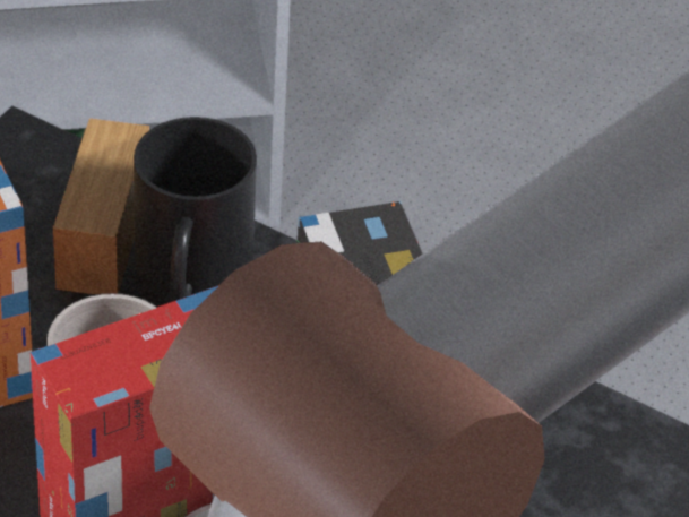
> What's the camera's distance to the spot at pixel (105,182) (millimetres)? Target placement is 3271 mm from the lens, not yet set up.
1584 mm
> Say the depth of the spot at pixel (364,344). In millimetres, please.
879 mm
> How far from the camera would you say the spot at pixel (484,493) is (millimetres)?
894 mm
